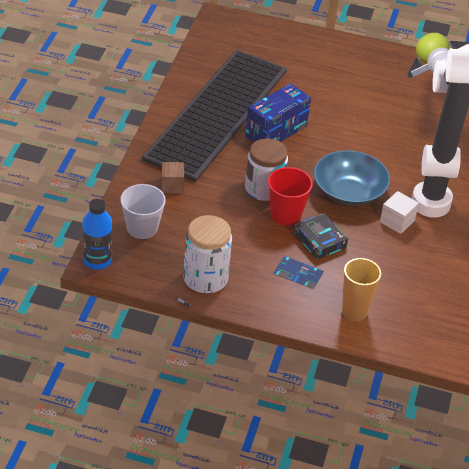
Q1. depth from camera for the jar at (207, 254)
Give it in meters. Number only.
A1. 2.51

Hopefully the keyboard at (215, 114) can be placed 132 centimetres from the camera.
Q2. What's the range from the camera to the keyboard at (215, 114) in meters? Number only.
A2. 2.94

